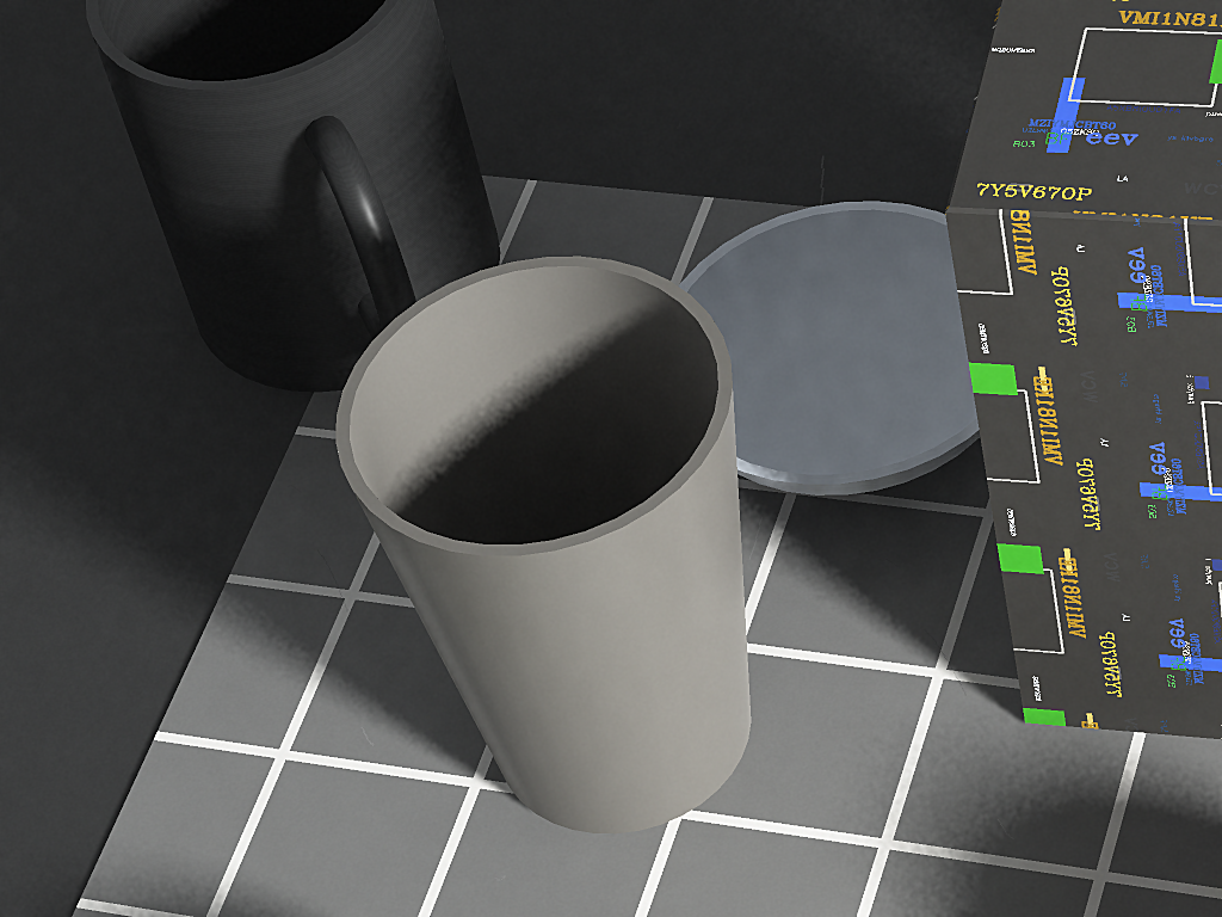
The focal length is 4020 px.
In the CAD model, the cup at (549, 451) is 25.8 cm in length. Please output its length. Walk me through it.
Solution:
Actual size ≈ 25.8 cm (your figure)
There's nothing to calculate: the length is 25.8 cm.
